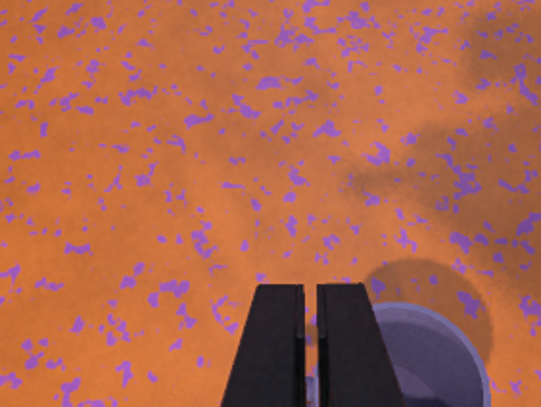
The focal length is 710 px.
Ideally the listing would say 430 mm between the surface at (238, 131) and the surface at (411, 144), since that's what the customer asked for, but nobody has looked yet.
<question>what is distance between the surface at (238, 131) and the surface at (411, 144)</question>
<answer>roughly 117 mm</answer>
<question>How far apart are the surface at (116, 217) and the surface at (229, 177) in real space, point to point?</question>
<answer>roughly 75 mm</answer>
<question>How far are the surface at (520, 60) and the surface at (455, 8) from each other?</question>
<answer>roughly 66 mm</answer>
